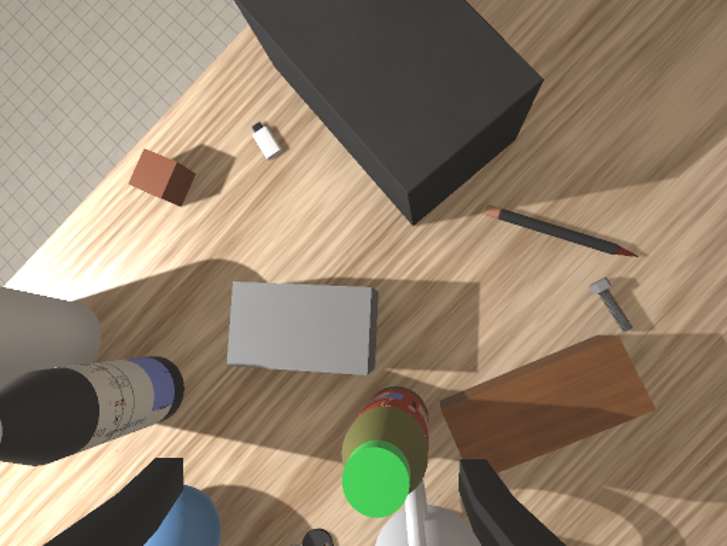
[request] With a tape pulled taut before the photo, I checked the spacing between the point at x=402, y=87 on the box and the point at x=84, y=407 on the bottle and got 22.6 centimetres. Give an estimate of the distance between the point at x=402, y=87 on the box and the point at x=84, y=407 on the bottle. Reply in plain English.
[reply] It's 22.6 centimetres.
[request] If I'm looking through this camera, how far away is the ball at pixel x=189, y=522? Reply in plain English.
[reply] 27.8 centimetres.
